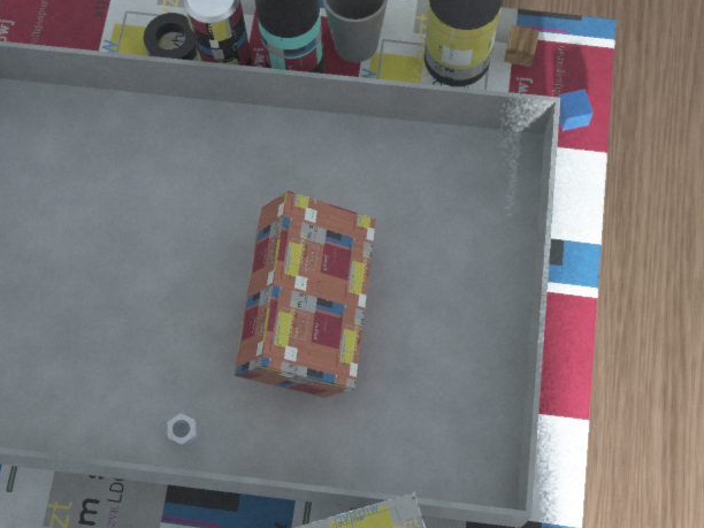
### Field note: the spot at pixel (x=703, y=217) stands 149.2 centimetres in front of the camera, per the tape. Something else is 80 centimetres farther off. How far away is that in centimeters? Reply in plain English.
That comes to 229.2 centimetres.

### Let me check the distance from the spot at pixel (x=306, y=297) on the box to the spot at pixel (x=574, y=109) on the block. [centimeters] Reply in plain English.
It comes to 28.1 centimetres.

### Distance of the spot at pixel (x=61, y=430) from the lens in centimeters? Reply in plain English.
88.8 centimetres from the camera.

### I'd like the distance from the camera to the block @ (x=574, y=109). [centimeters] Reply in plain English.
It's 94.9 centimetres away.

